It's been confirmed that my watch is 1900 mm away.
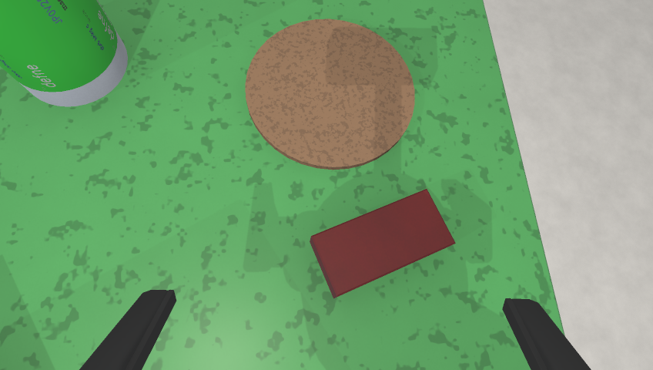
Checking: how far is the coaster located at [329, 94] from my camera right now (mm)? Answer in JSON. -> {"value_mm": 231}
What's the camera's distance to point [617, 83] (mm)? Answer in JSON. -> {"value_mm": 1108}
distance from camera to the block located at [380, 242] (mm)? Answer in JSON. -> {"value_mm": 192}
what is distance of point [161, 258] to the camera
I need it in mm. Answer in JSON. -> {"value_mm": 196}
